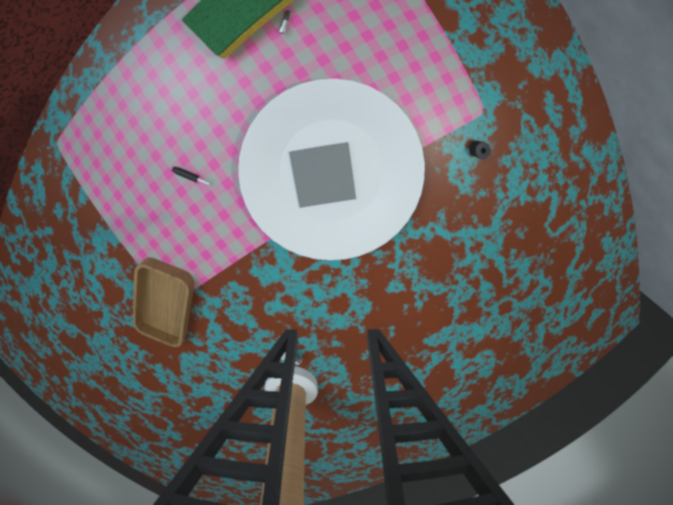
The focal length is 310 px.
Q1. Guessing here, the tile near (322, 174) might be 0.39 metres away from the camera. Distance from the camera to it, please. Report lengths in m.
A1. Around 0.354 metres.

